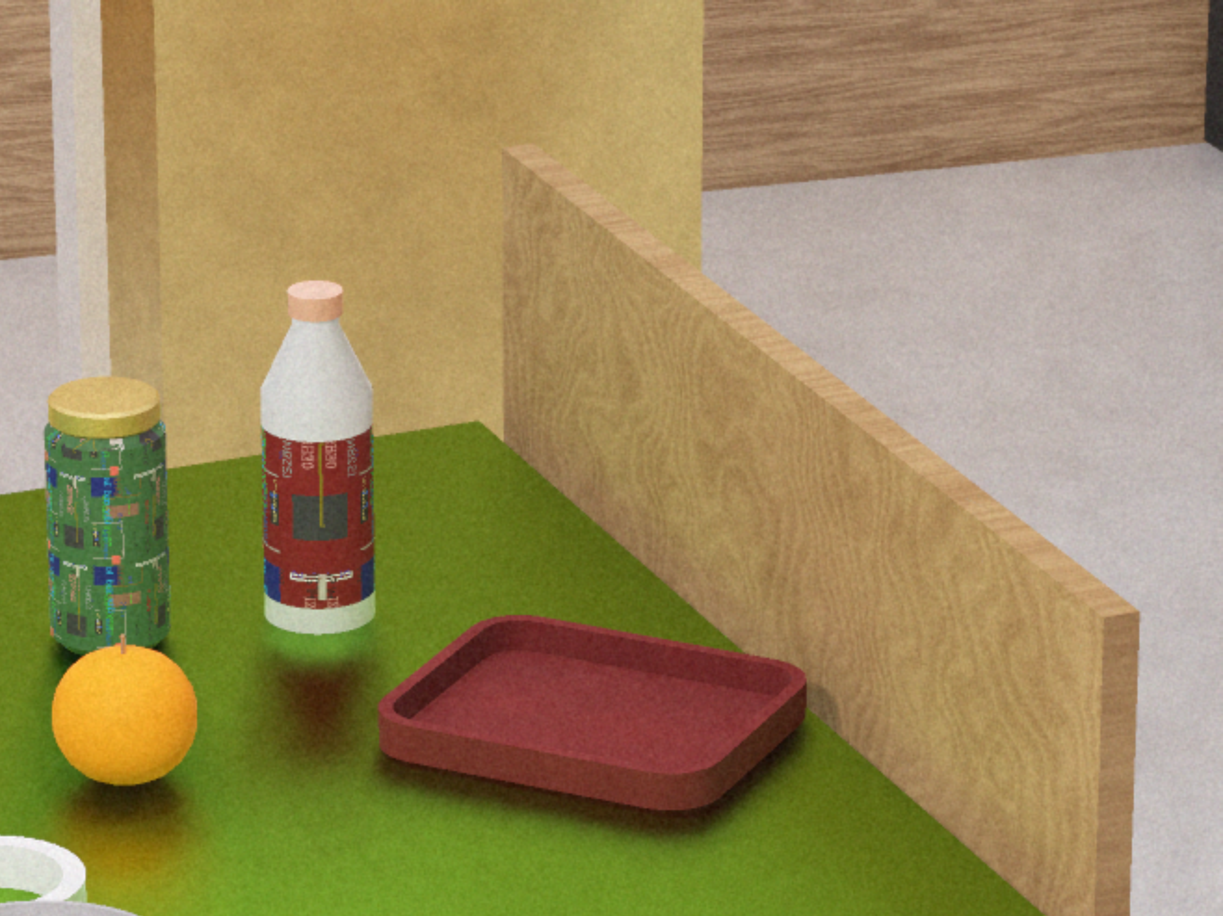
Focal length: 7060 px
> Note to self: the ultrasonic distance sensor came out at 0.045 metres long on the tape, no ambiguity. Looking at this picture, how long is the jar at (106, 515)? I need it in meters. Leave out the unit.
0.15
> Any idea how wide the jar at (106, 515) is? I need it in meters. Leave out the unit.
0.06
